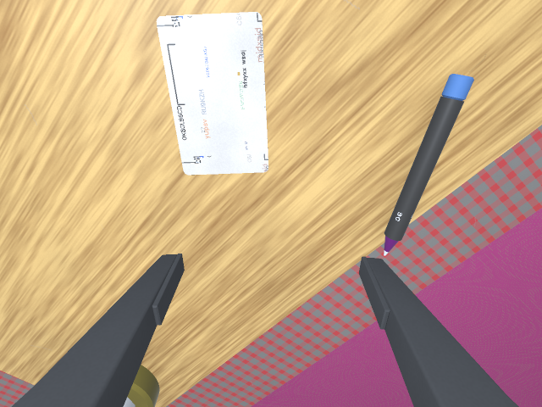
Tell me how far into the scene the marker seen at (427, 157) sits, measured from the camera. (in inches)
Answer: 6.8 in
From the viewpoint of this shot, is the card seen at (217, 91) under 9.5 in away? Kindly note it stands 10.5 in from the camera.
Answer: no
